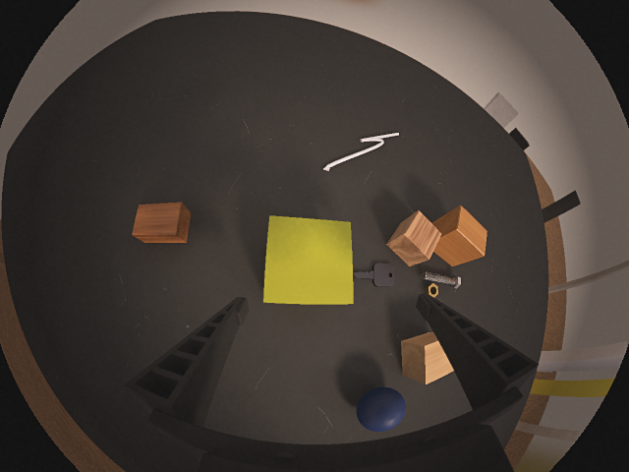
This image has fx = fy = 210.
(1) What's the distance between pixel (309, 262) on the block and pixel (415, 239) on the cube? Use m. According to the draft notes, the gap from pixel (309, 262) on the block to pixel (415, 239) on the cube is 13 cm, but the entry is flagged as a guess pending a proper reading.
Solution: 0.095 m
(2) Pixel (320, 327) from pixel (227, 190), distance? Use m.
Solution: 0.144 m
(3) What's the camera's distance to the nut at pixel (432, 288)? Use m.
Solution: 0.177 m
